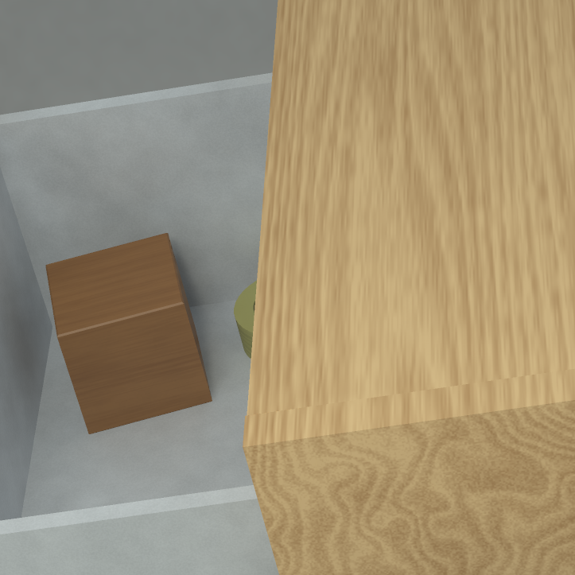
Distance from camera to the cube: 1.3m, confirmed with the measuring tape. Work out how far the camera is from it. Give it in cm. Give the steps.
Distance from the camera: about 130.0 cm, as given
There's nothing to calculate: the depth is 130.0 cm.
